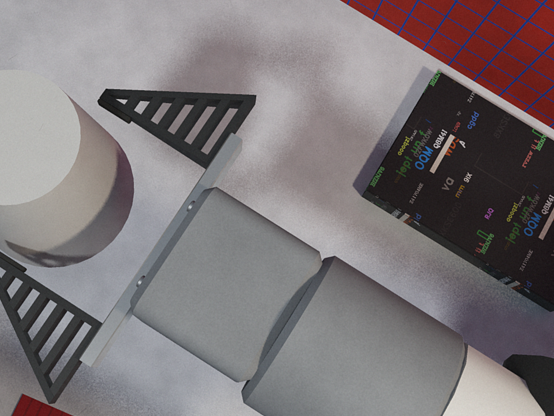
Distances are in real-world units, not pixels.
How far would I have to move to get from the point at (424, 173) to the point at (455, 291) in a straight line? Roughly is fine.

Roughly 10 cm

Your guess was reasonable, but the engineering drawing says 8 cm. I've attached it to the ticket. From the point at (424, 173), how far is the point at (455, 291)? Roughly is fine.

8 cm

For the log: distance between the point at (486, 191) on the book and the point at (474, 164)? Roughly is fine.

Roughly 2 cm

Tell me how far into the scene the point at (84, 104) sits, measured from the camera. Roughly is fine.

Roughly 54 cm

